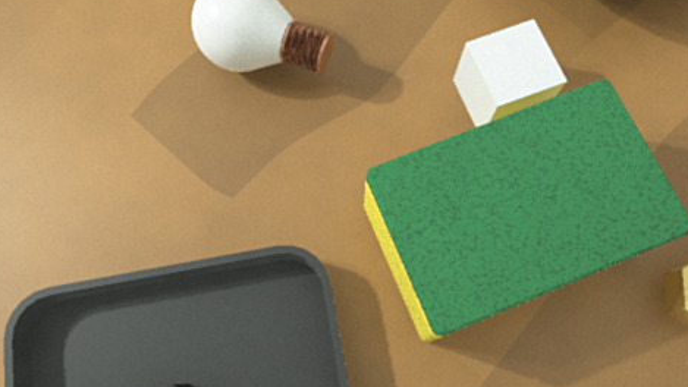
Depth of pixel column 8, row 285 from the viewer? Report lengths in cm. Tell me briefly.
Pixel column 8, row 285 is at a depth of 22.3 cm.
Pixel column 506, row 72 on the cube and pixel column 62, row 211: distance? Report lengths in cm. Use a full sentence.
From pixel column 506, row 72 on the cube to pixel column 62, row 211 it is 18.5 cm.
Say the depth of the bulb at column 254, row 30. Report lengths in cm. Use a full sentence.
The bulb at column 254, row 30 is at a depth of 22.2 cm.
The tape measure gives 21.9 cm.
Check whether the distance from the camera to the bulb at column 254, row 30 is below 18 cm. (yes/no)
No.
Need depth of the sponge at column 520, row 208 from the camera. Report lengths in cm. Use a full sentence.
The depth at the sponge at column 520, row 208 is 18.8 cm.
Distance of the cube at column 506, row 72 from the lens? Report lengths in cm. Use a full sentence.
The cube at column 506, row 72 is at a depth of 21.5 cm.
